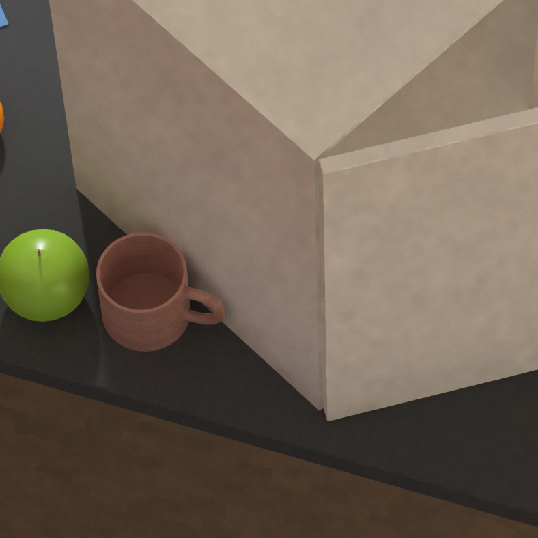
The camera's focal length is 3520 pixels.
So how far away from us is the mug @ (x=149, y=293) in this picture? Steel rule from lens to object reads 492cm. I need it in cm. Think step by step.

Depth ~ 492.0 cm (as stated)
Answer: 492.0 cm
